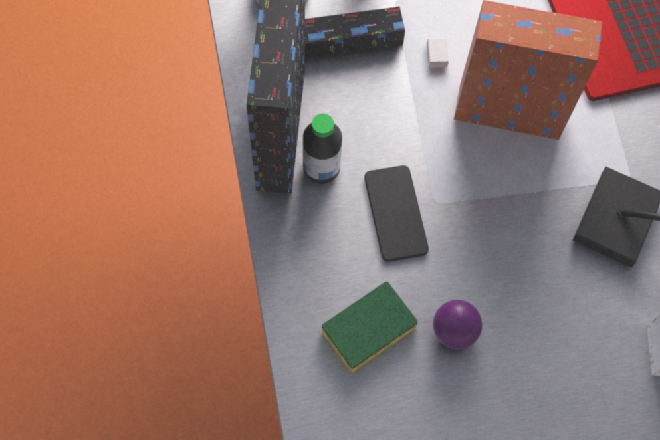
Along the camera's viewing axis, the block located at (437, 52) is 162 cm out.
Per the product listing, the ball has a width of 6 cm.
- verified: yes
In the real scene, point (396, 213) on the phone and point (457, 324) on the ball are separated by 19 cm, point to point.
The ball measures 6 cm across.
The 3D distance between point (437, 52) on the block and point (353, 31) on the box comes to 12 cm.
